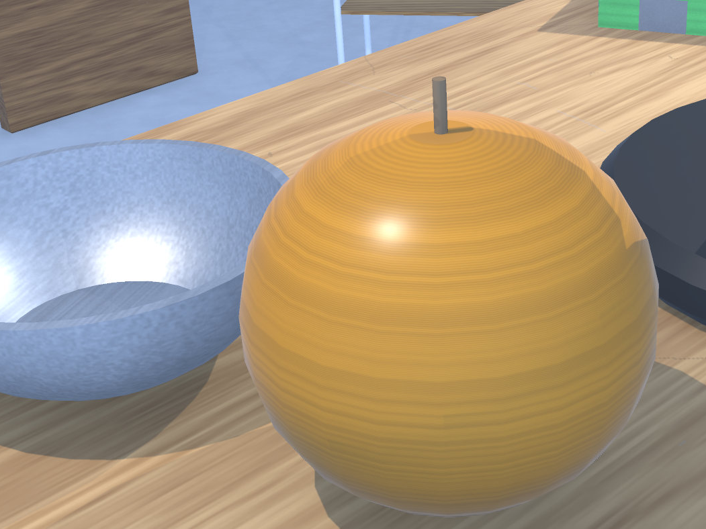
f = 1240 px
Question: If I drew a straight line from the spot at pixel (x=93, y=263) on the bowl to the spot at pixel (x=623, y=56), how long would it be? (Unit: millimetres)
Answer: 241 millimeters

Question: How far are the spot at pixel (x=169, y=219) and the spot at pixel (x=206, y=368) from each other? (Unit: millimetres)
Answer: 55 millimeters

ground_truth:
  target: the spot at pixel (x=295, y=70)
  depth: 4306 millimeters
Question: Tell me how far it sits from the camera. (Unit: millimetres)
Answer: 4306 millimeters

